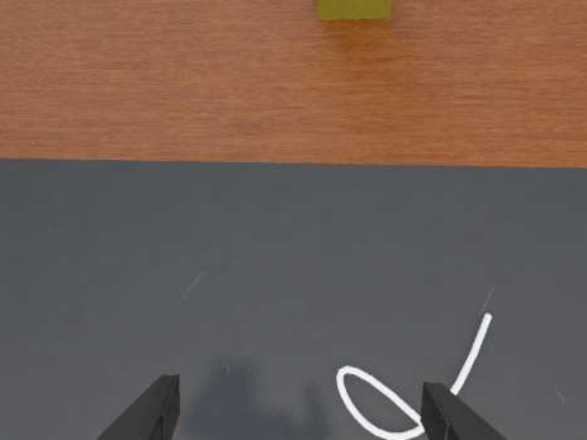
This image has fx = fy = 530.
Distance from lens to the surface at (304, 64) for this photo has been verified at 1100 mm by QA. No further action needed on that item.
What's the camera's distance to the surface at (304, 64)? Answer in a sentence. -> The camera is separated from the surface at (304, 64) by 1100 mm.
